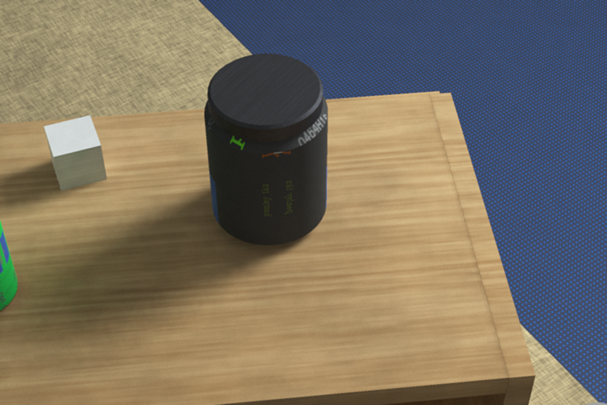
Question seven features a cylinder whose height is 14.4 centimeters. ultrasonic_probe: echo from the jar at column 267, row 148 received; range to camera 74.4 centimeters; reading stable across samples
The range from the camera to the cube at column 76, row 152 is 83.5 centimeters.
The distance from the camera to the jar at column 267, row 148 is 74.4 centimeters.
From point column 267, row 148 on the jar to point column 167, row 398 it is 17.2 centimeters.
